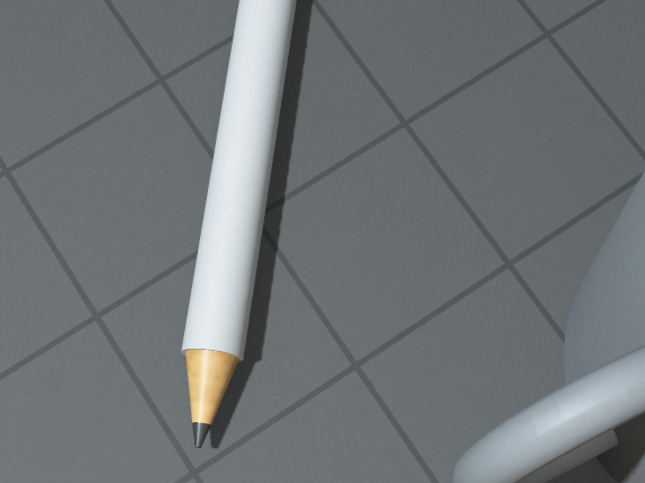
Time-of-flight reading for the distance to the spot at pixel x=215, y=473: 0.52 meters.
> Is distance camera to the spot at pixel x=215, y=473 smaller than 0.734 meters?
yep
